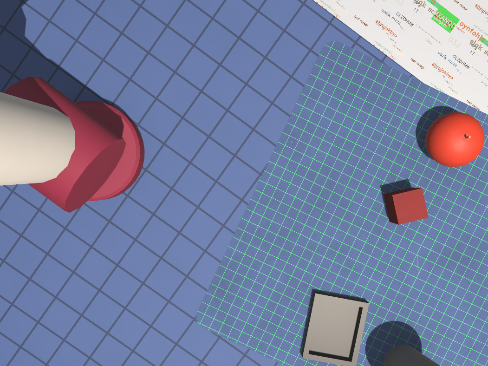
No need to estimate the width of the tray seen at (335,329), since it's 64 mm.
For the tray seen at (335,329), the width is 64 mm.
